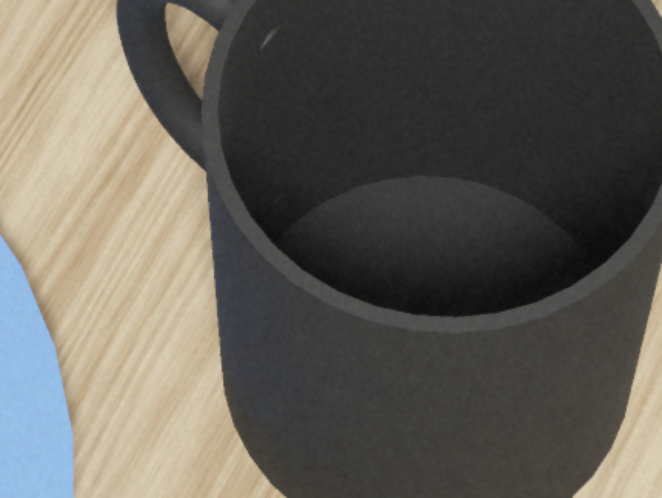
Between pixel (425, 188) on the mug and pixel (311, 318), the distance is 12.8 centimeters.
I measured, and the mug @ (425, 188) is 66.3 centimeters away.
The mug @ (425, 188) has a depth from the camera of 66.3 centimeters.
